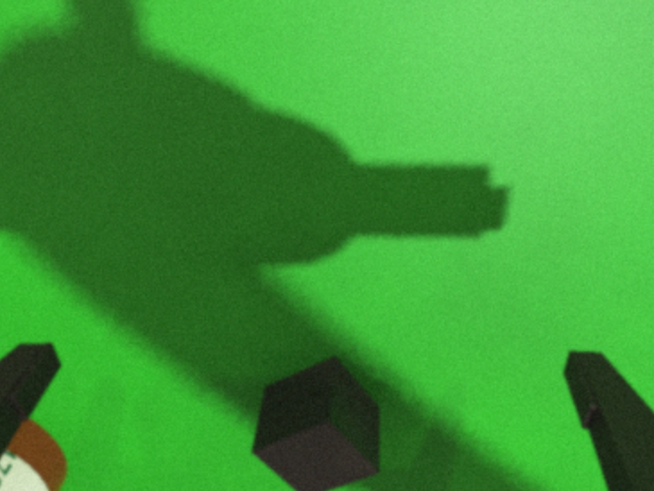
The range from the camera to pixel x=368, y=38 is 13.7 cm.
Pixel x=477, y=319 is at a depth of 17.8 cm.
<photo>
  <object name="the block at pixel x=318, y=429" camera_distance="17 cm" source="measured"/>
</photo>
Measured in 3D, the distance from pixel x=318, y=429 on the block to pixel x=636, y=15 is 13.3 cm.
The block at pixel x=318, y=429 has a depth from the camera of 17 cm.
